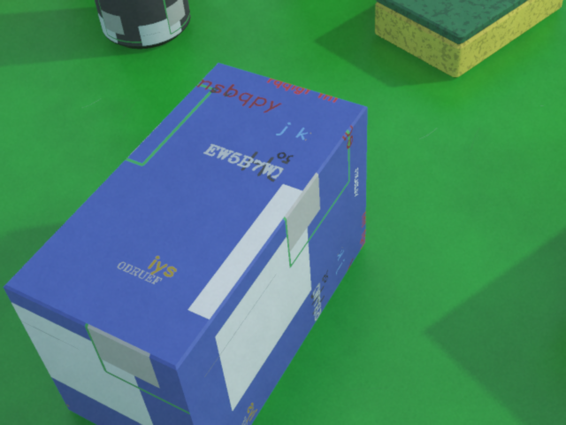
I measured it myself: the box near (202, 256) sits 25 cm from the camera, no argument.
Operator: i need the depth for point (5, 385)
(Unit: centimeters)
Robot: Approximately 31.5 cm.
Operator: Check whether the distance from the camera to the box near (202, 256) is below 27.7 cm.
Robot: Yep.
